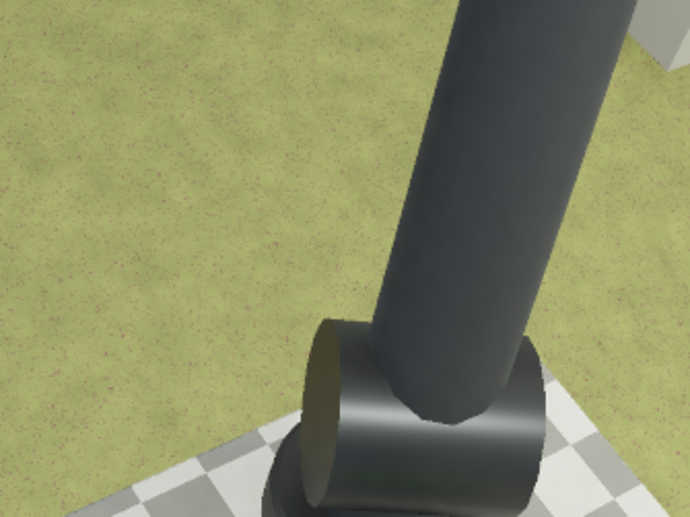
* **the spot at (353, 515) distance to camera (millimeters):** 890
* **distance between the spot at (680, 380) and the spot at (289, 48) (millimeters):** 776
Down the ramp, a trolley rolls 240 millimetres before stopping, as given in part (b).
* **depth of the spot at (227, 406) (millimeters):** 2077
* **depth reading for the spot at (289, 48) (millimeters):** 2519
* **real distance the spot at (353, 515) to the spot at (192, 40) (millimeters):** 1677
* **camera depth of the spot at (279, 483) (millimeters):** 915
